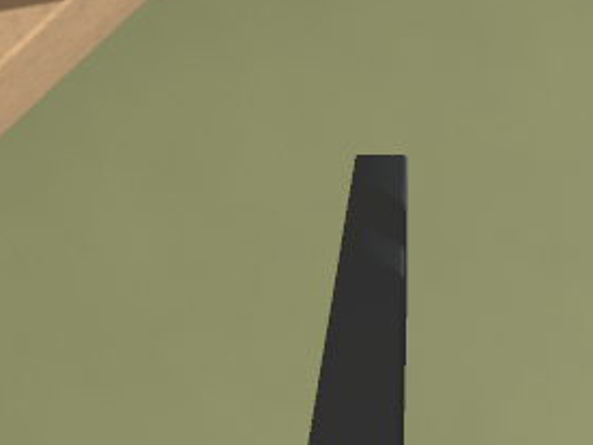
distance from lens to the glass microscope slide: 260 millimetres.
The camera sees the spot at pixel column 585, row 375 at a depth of 265 millimetres.
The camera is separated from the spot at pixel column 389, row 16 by 260 millimetres.
